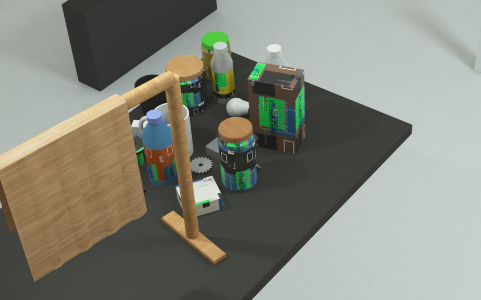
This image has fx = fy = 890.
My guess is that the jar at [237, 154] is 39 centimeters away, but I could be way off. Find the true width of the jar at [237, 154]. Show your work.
Distance: about 172.8 cm
Endpoints: (219, 155), (255, 153)
Size in the image = sqrt((255 - 219)^2 + (155 - 153)^2) = 36 px
Physical size = distance * size in the image / focal length = 172.8 * 36 / 890 = 7.0 cm
